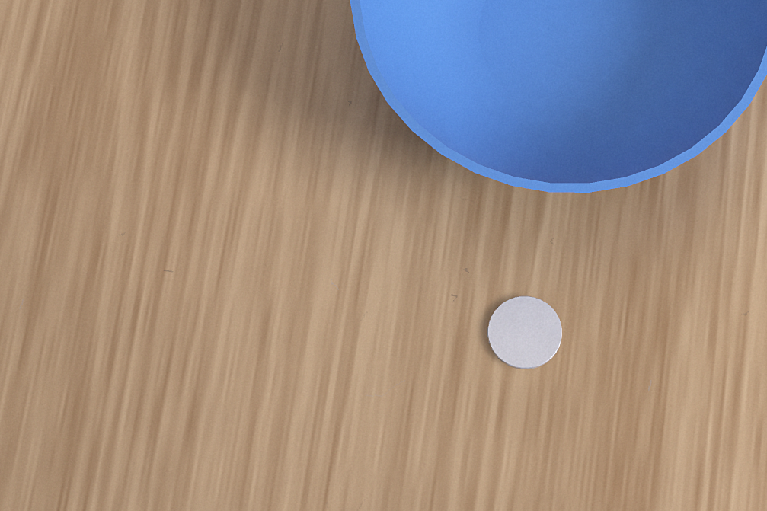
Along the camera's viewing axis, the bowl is 70.2 centimeters out.
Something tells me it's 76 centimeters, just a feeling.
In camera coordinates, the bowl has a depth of 70.2 centimeters.
